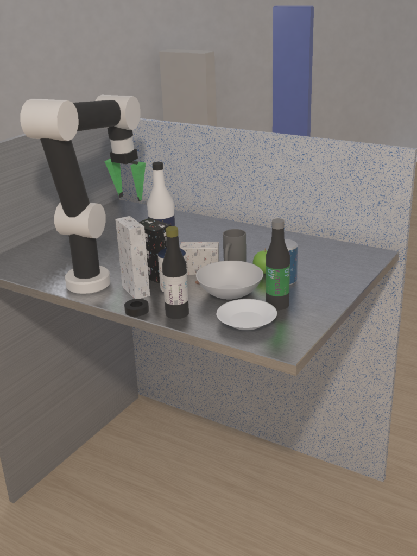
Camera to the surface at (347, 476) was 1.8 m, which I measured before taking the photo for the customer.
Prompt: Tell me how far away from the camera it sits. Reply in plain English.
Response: That's given as 1.8 m.

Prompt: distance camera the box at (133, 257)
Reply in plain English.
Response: It's 1.28 m away.

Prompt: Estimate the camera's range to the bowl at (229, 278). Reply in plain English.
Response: 1.36 m.

